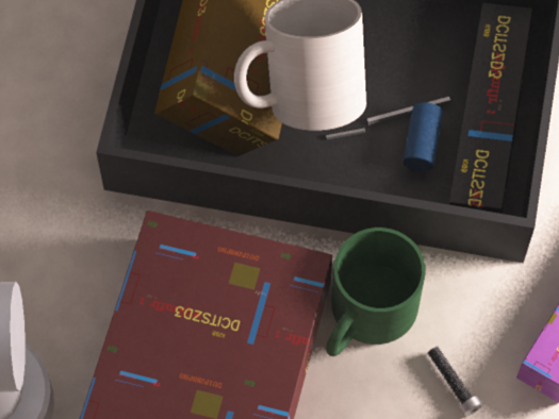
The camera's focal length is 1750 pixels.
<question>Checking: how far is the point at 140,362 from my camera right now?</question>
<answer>Roughly 4.7 feet from the viewpoint.</answer>
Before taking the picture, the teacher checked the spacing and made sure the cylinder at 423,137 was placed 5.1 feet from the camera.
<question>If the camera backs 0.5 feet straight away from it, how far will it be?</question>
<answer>It works out to 5.6 feet.</answer>
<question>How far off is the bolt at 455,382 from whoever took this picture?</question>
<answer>That's 4.8 feet.</answer>
